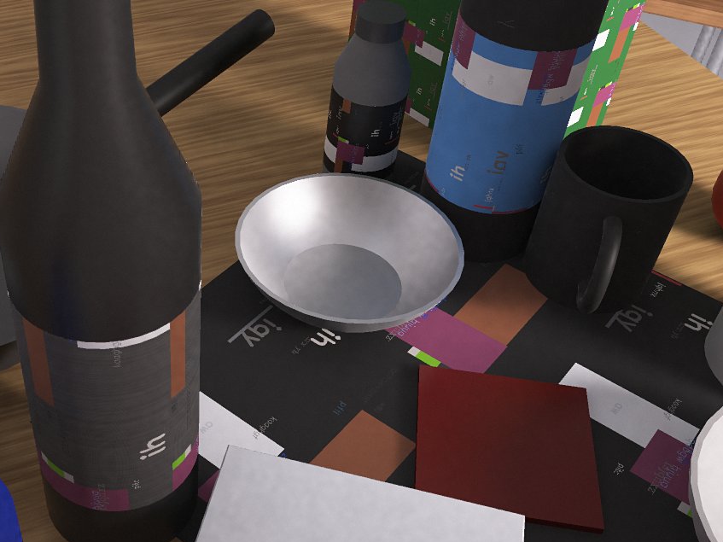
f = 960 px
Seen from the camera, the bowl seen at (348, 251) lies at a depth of 611 mm.
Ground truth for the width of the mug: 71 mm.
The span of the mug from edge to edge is 71 mm.
